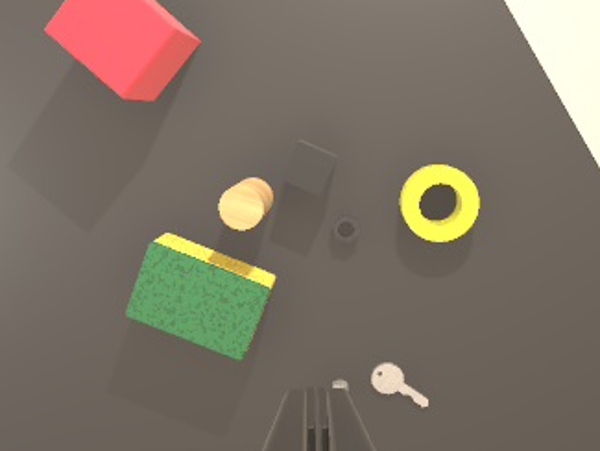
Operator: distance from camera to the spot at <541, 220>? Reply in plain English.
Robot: Roughly 43.1 cm from the viewpoint.
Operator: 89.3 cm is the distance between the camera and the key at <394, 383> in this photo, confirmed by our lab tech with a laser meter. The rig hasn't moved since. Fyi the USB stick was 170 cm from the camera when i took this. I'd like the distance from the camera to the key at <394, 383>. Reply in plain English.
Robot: From what you told me, 89.3 cm.
